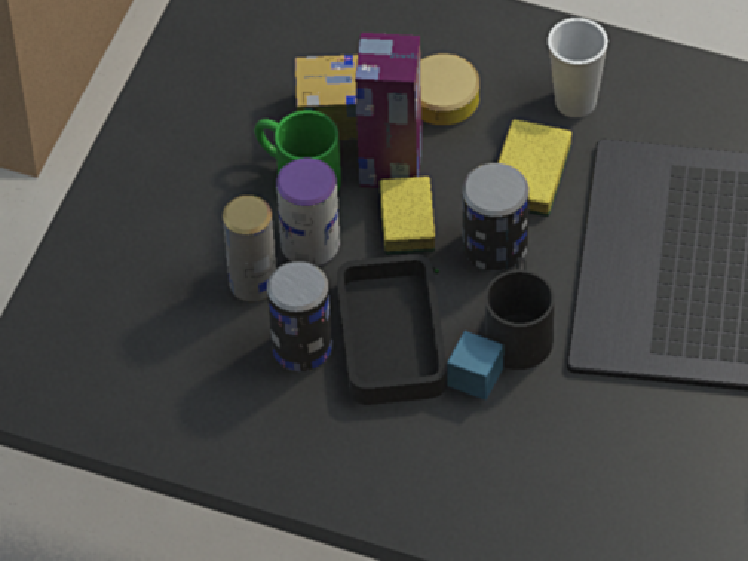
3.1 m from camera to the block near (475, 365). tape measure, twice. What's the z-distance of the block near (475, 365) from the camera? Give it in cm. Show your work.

Distance from the camera: about 310.0 cm (as stated)
No estimate is needed, so the answer is 310.0 cm.
